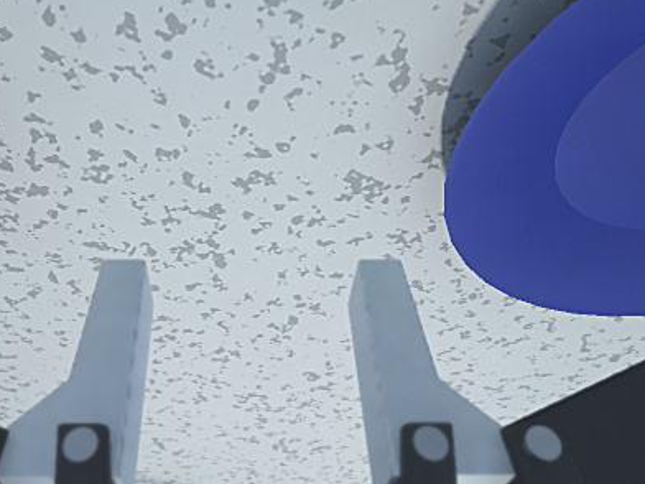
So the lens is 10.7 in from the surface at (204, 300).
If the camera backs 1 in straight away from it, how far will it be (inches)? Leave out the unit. 11.7
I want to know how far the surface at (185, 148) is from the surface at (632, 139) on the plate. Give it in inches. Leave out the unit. 5.5
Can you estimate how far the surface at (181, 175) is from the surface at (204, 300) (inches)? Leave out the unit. 3.1
